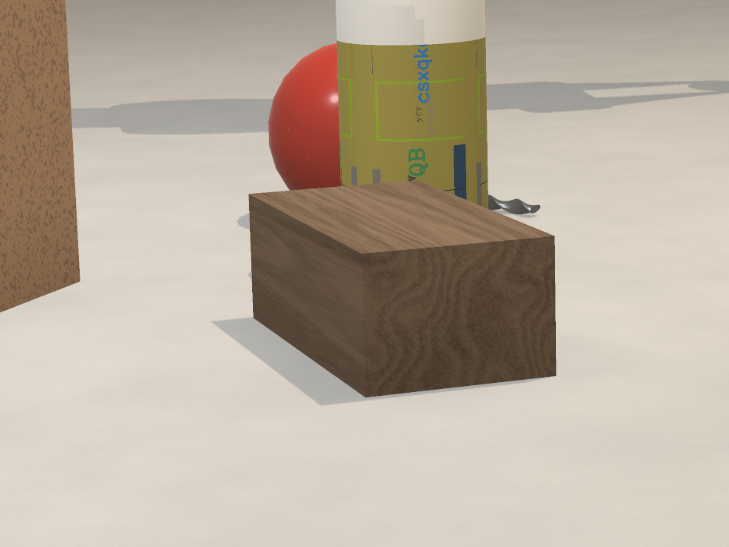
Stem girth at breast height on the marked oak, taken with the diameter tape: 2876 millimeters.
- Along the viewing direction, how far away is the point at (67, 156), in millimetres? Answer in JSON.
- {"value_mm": 795}
